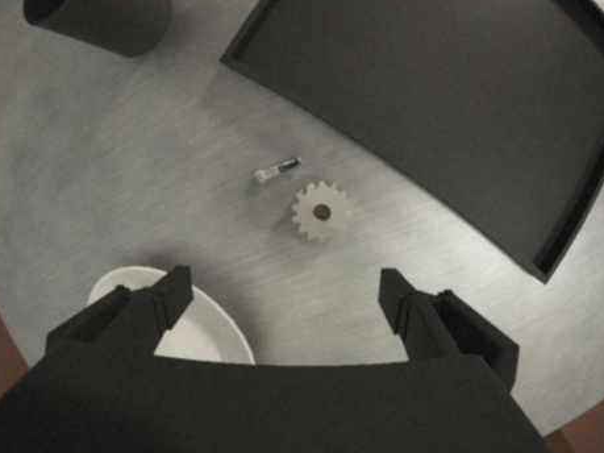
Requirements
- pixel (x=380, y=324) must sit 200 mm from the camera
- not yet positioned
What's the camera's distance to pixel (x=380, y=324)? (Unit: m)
0.241
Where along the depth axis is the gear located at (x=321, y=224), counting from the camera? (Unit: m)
0.207
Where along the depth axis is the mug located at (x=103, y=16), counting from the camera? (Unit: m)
0.136
